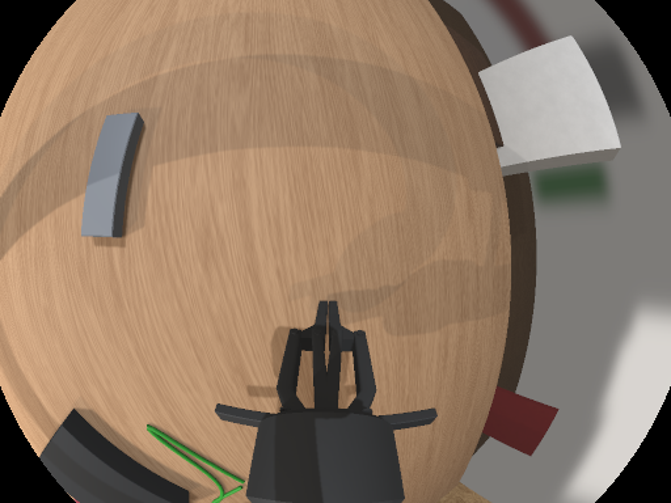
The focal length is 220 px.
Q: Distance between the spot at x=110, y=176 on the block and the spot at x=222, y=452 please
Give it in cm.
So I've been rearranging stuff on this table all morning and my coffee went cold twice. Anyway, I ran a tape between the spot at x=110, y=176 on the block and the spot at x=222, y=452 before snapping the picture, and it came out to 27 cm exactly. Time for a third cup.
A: 27
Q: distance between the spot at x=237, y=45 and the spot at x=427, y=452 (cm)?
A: 69.3
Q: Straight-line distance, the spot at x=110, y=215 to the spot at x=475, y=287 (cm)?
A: 43.3
